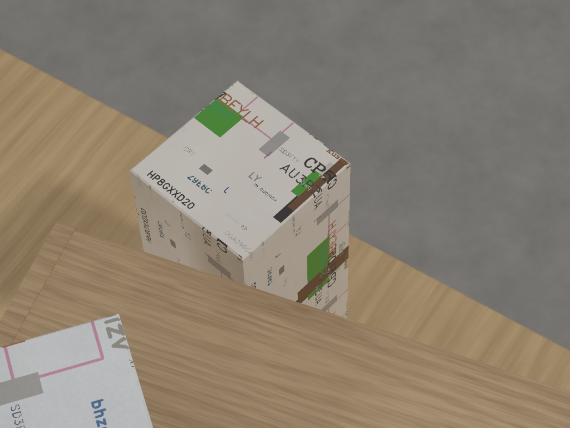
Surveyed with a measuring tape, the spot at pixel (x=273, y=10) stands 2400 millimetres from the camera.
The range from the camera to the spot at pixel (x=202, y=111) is 777 millimetres.
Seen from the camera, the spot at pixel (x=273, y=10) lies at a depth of 2400 millimetres.
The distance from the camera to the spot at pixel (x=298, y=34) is 2372 millimetres.
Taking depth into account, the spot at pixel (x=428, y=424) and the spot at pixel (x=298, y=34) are 1854 millimetres apart.
